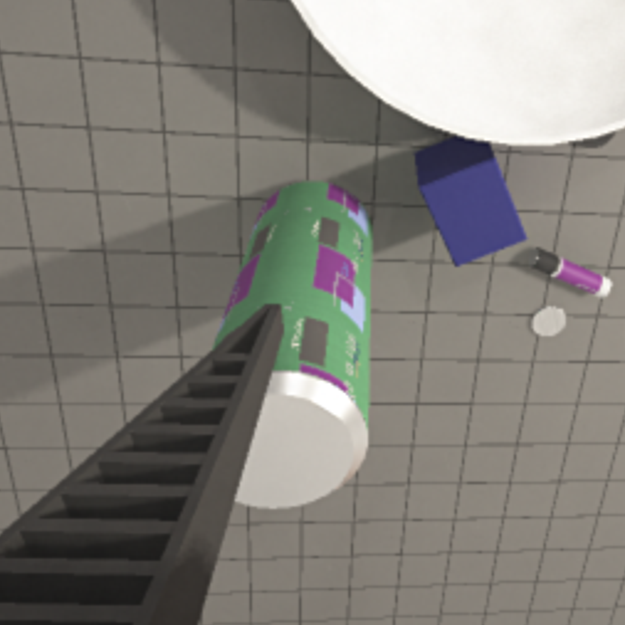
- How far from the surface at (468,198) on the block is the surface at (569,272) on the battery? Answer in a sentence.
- I'd say 3.3 inches.
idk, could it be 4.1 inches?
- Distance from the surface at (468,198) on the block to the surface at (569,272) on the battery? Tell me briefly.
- approx 3.3 inches
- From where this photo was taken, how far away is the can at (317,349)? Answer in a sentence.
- It's 8.3 inches away.
